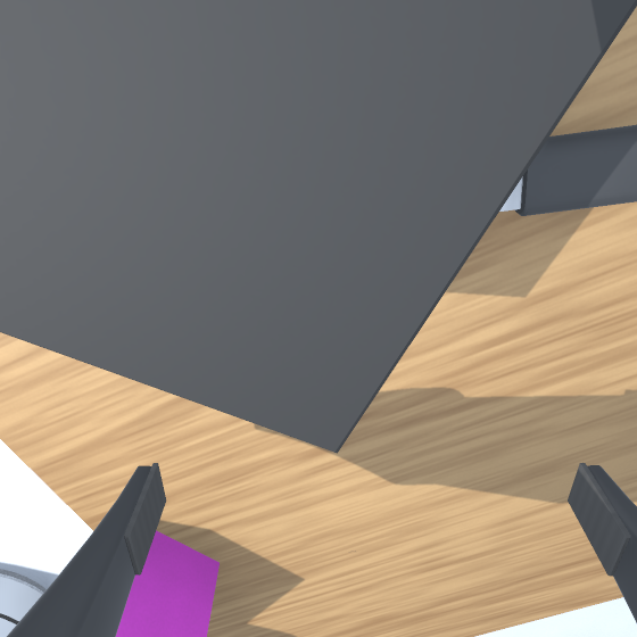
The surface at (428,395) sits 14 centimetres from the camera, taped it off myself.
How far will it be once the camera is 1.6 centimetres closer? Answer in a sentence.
That comes to 12.4 centimetres.
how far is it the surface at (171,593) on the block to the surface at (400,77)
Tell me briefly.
Straight line: 16 centimetres.
